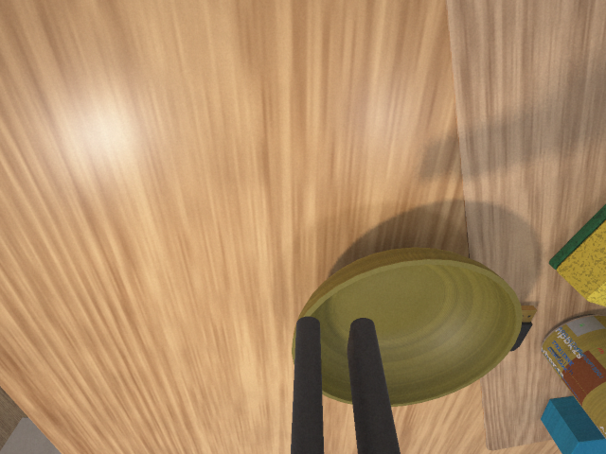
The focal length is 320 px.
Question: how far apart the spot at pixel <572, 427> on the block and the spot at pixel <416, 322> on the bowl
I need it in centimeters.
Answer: 18.8

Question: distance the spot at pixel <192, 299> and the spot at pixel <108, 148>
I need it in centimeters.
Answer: 10.3

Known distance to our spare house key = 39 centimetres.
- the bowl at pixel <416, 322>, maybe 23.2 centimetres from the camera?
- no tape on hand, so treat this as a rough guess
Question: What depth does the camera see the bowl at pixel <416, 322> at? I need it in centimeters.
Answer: 22.2

